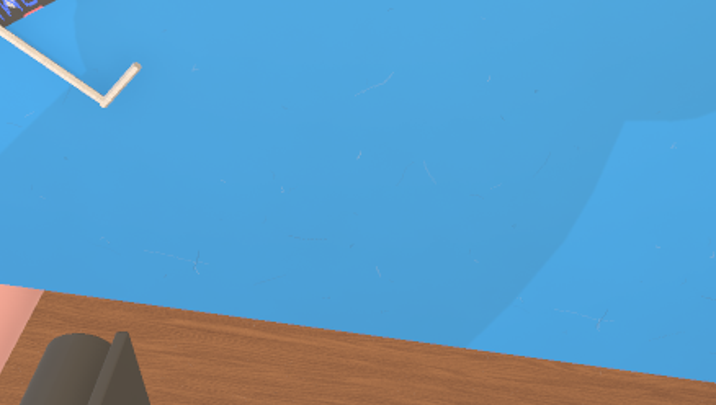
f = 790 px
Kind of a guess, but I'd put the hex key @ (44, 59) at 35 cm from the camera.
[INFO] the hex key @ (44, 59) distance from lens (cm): 29.8
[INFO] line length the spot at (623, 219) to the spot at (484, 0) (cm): 12.3
